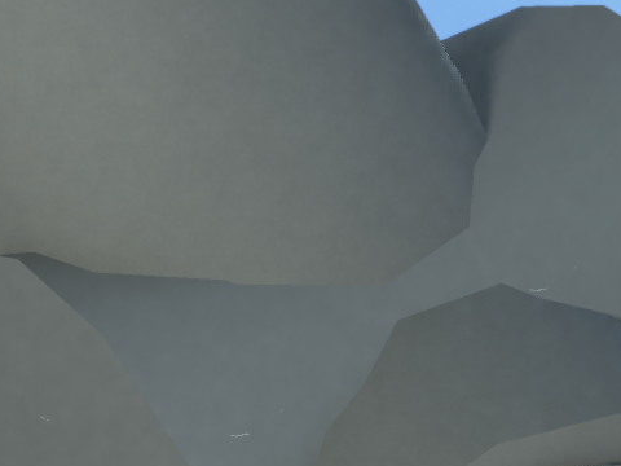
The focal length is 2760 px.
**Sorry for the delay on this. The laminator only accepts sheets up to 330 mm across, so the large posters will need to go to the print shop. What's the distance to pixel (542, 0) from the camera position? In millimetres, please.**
2722 mm.

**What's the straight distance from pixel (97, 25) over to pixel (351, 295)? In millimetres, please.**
54 mm.

